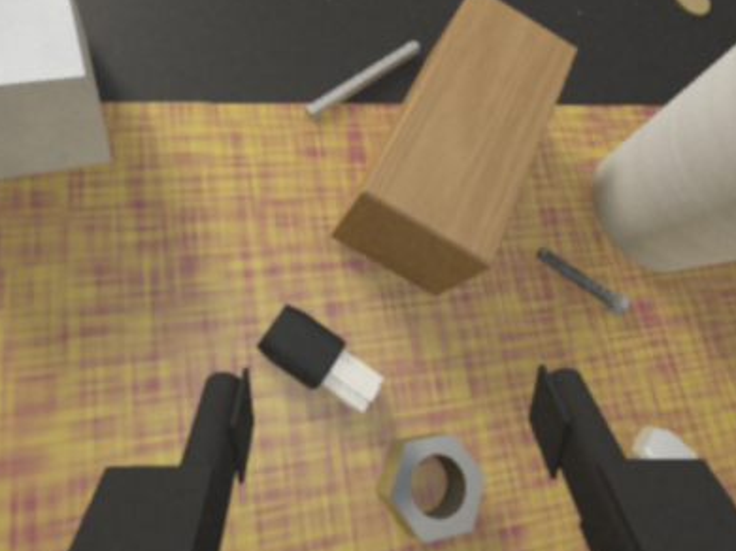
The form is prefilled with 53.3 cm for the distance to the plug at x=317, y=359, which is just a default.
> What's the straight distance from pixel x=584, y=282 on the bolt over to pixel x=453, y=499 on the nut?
Going straight from pixel x=584, y=282 on the bolt to pixel x=453, y=499 on the nut covers 8.9 cm.
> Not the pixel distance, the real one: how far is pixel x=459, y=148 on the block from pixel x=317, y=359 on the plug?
Between pixel x=459, y=148 on the block and pixel x=317, y=359 on the plug, the distance is 7.3 cm.
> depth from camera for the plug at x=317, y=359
The scene depth at the plug at x=317, y=359 is 15.8 cm.
